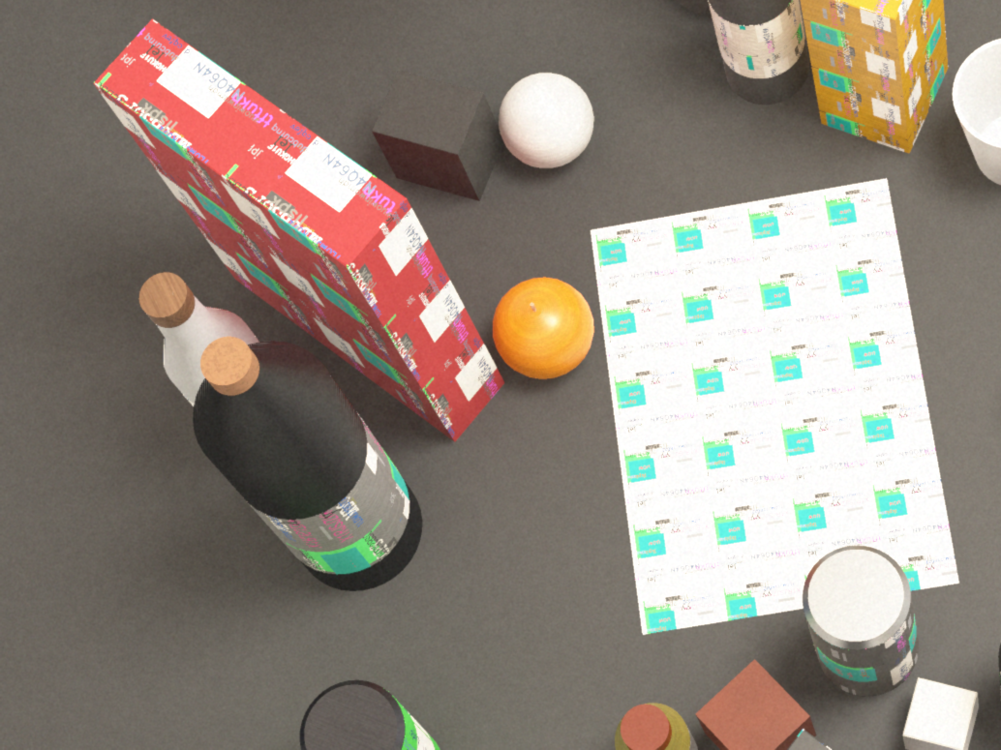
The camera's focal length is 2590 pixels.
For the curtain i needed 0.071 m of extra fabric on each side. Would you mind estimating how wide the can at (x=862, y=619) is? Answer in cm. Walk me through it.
Distance from the camera ≈ 156.3 cm
Edge pixels: (809, 629), (913, 612)
Apparent size = √((913 − 809)² + (629 − 612)²) = 105 px
Real size = distance from the camera × apparent size ÷ focal length = 156.3 × 105 ÷ 2590 = 6.3 cm
